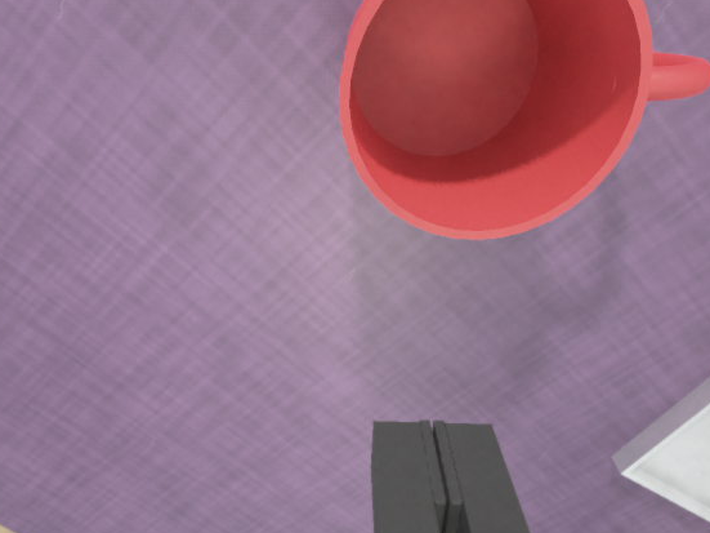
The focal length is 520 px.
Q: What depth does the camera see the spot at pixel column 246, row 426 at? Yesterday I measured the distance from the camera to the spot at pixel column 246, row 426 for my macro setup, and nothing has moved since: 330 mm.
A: 330 mm.
